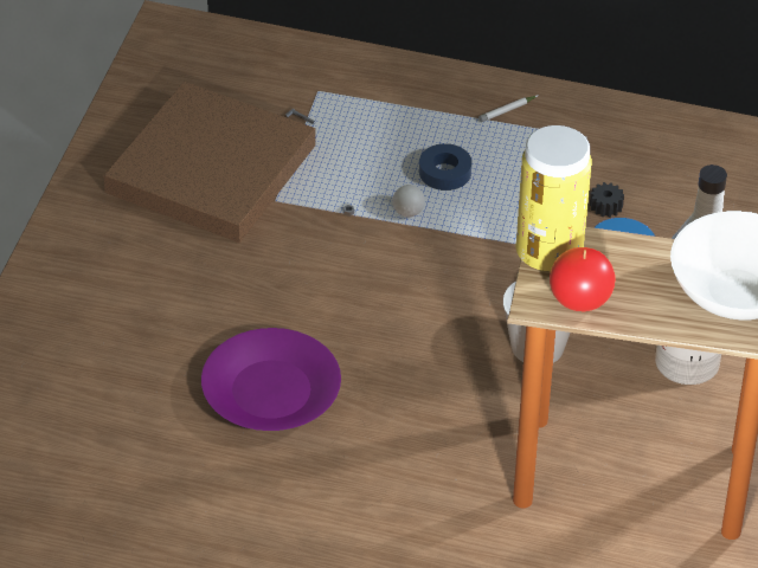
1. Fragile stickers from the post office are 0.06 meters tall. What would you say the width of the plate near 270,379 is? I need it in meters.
0.16 m
